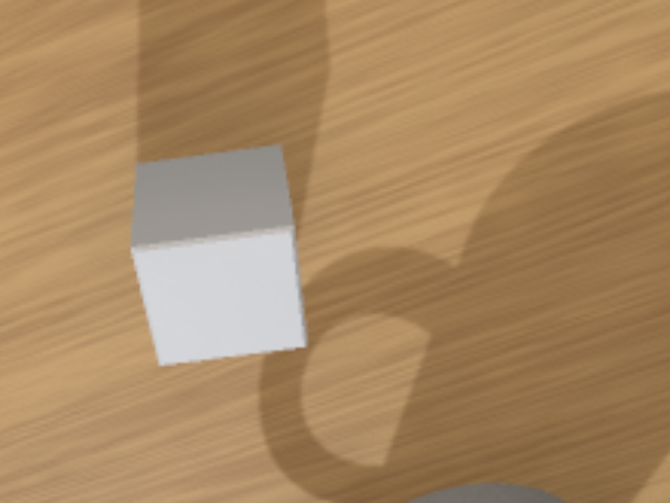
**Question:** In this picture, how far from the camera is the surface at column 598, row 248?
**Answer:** ~22.3 cm.

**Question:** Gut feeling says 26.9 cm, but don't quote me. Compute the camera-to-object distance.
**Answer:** ~22.3 cm.

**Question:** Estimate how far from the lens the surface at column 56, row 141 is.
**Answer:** ~18.8 cm.

